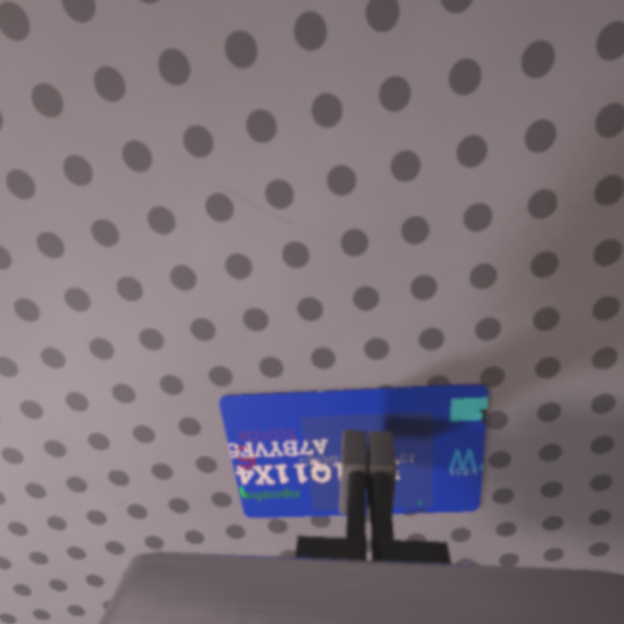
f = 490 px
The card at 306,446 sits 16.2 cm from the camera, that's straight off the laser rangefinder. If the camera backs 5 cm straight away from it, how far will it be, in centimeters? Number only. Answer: 21.2
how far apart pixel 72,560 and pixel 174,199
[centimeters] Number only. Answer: 15.6
